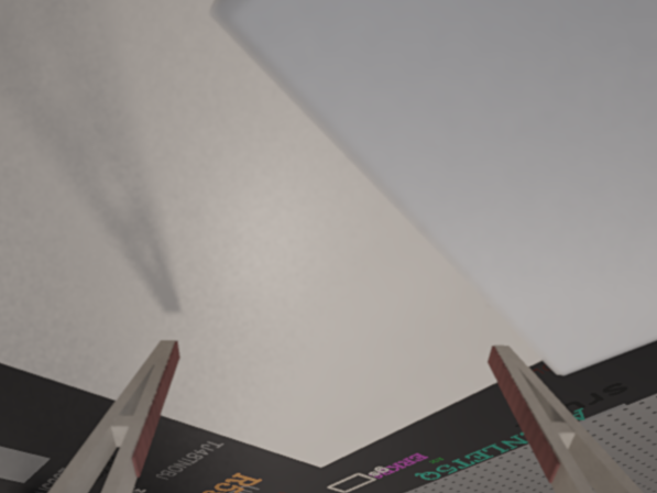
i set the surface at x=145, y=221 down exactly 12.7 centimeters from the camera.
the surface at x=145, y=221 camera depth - 12.7 centimeters.
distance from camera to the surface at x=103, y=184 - 11.7 centimeters.
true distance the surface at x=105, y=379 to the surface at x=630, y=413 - 276.3 centimeters.
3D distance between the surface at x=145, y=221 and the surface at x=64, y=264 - 3.4 centimeters.
